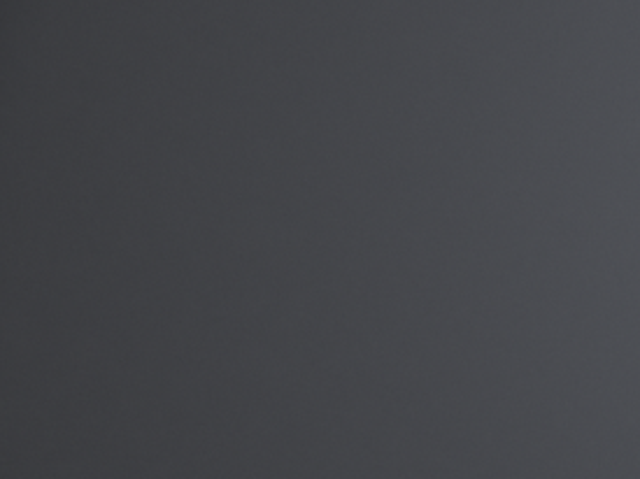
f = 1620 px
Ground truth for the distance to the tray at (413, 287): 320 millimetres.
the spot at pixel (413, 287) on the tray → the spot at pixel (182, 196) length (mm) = 51
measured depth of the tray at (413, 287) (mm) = 320
